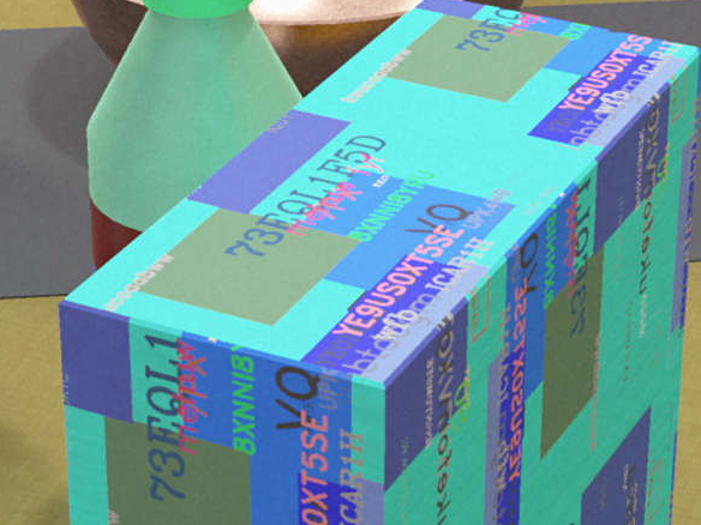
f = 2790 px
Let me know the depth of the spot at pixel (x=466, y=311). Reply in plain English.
The camera is separated from the spot at pixel (x=466, y=311) by 19.8 inches.
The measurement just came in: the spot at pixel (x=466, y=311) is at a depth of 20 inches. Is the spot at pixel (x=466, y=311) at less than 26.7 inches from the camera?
Yes.
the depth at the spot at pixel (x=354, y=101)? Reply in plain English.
The depth at the spot at pixel (x=354, y=101) is 22.8 inches.
